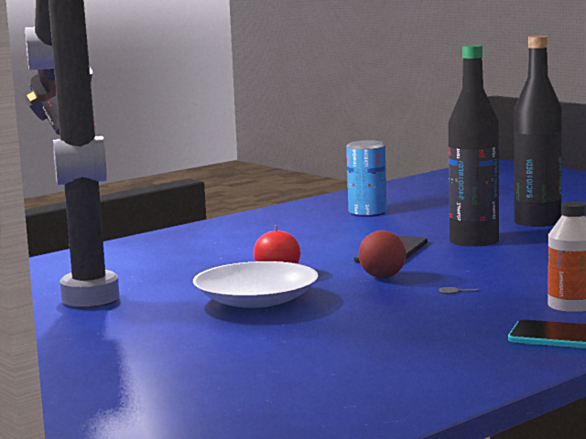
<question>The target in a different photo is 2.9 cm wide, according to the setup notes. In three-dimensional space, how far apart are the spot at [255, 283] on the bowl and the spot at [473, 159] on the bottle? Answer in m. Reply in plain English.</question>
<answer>roughly 0.4 m</answer>
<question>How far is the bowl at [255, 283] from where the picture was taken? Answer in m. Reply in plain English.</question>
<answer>1.78 m, roughly.</answer>
